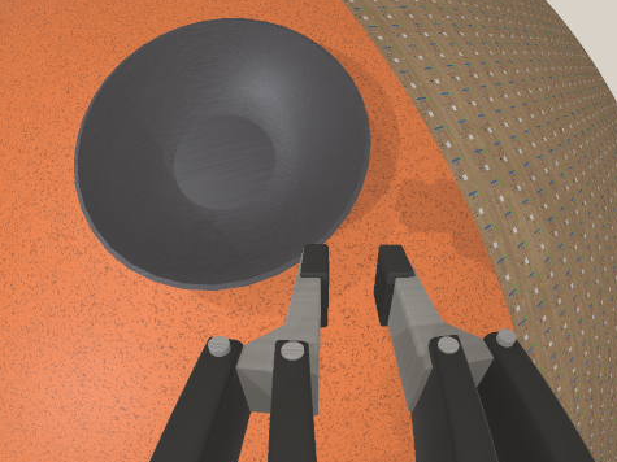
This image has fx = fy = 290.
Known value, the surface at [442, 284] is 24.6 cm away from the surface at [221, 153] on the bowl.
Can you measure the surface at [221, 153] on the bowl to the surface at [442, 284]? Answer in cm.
24.6
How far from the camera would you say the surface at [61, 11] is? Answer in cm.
26
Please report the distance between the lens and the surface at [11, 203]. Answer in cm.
21.2
